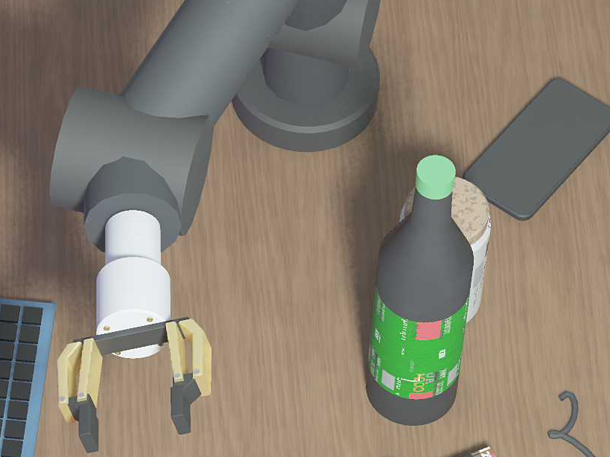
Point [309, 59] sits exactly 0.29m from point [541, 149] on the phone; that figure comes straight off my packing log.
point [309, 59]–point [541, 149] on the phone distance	0.29m
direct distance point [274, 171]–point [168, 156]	0.45m
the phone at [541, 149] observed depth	4.38m
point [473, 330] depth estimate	4.25m
